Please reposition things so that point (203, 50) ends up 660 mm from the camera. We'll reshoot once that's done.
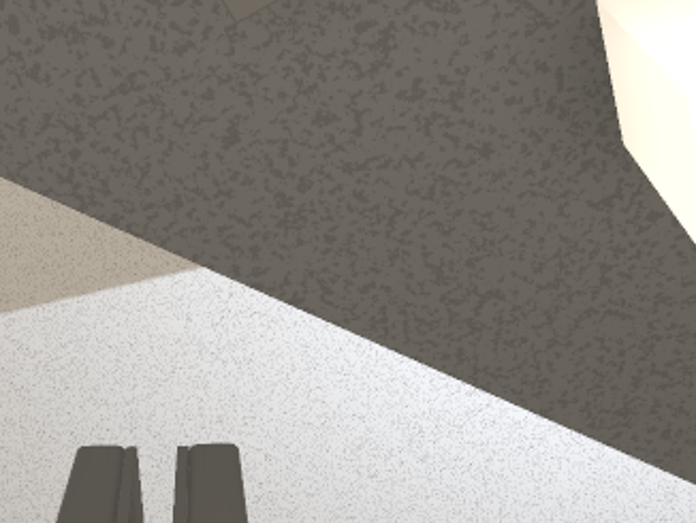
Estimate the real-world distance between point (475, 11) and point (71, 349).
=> 1092 mm
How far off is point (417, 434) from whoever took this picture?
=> 1416 mm
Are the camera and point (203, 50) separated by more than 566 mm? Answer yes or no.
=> no
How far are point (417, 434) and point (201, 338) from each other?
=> 371 mm
